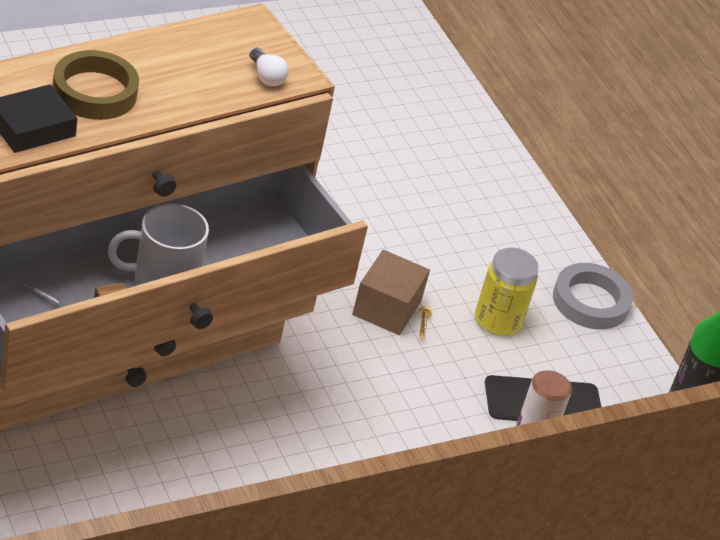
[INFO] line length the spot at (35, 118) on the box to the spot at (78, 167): 0.07 m
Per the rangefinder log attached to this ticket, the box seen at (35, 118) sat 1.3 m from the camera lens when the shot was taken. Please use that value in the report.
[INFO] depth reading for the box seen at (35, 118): 1.3 m
